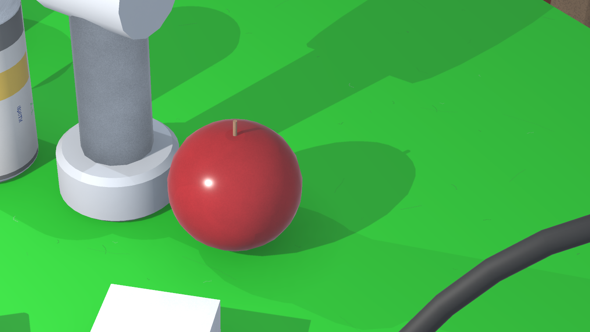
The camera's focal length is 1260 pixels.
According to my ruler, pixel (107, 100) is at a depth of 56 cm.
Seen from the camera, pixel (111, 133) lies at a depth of 57 cm.
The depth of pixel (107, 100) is 56 cm.
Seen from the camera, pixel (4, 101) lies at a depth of 58 cm.
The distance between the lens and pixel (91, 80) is 56 cm.
